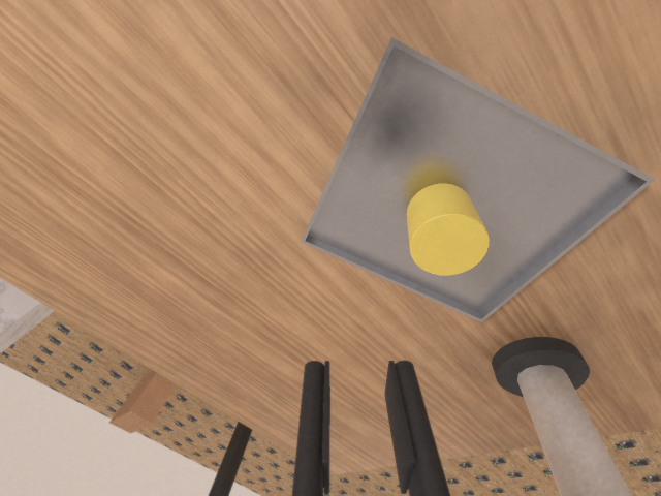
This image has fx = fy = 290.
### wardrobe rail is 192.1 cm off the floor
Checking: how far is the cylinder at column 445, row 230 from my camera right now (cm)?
20 cm

